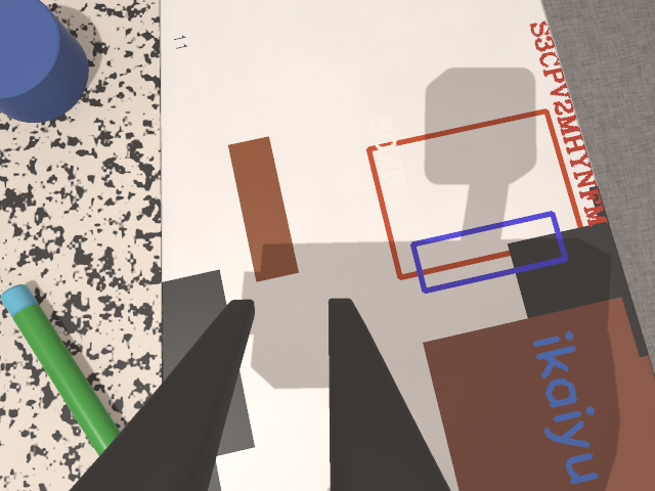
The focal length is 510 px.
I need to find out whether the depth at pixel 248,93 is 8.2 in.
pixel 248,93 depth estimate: 8.9 in
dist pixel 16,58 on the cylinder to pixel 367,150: 5.7 in
